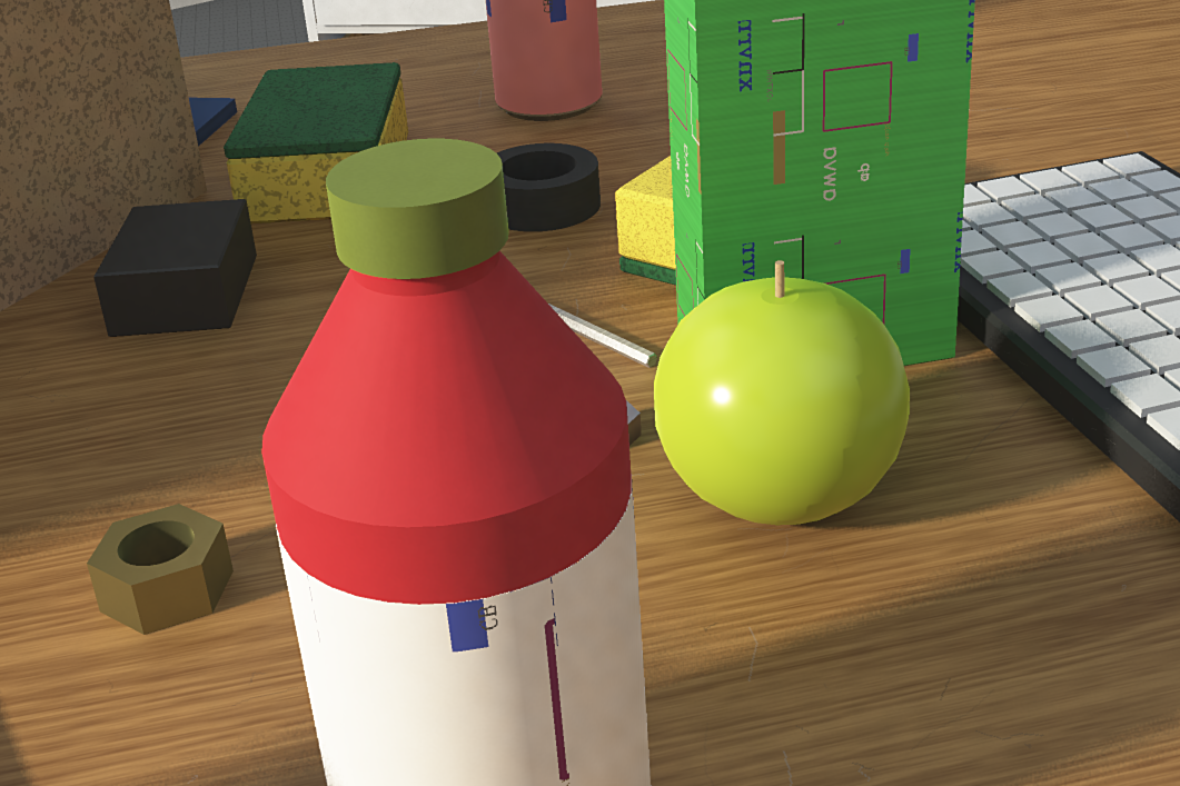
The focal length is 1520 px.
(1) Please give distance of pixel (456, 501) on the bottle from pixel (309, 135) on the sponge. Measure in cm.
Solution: 40.9 centimetres
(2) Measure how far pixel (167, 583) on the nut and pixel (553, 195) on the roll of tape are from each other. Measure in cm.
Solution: 26 centimetres
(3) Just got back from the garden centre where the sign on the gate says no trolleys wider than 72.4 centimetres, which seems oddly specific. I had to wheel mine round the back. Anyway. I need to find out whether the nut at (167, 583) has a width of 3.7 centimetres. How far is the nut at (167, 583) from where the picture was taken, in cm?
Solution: 40.6 centimetres
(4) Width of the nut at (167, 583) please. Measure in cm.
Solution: 3.6 centimetres
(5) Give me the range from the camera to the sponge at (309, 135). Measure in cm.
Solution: 63.4 centimetres
